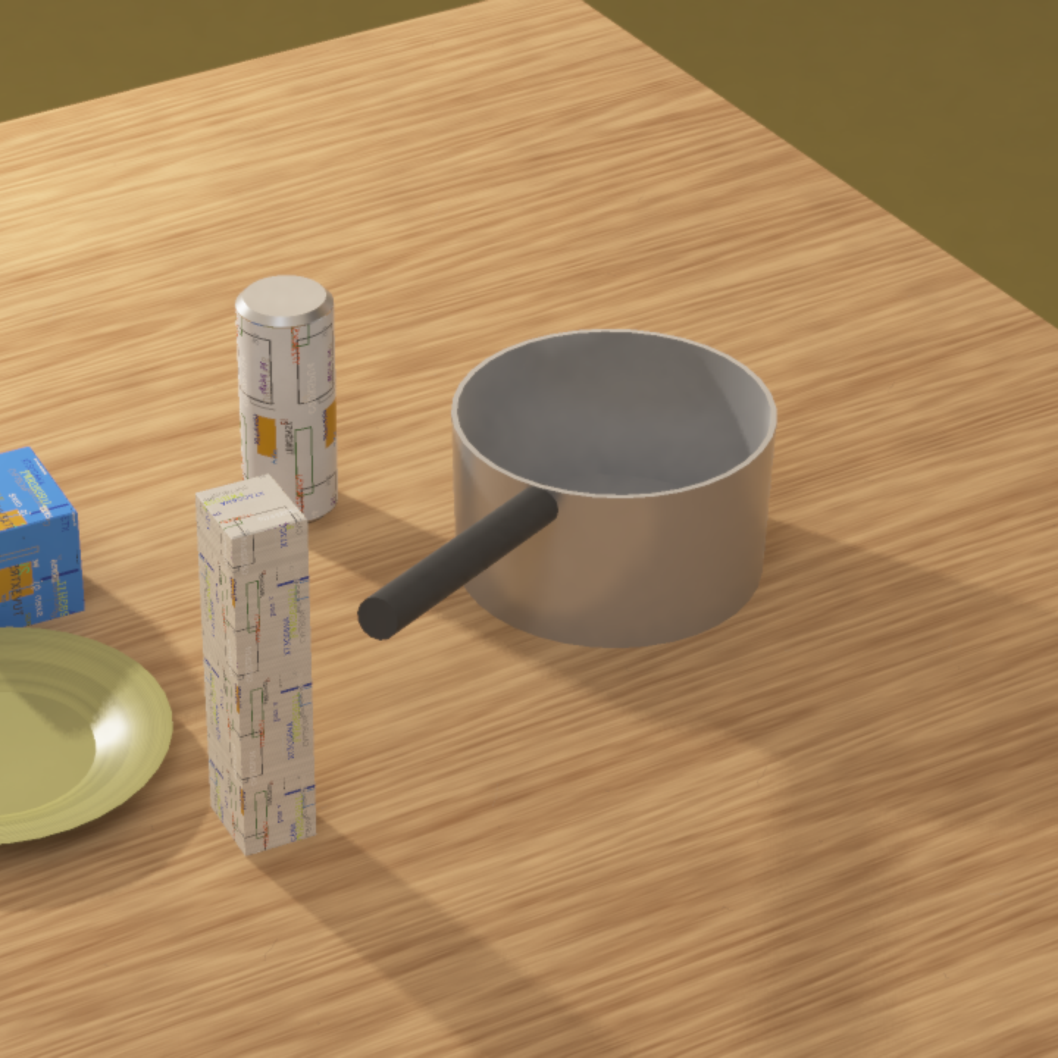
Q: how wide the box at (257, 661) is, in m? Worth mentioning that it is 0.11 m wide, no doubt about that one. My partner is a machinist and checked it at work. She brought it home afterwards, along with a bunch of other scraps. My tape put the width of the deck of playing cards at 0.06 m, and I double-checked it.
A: 0.11 m
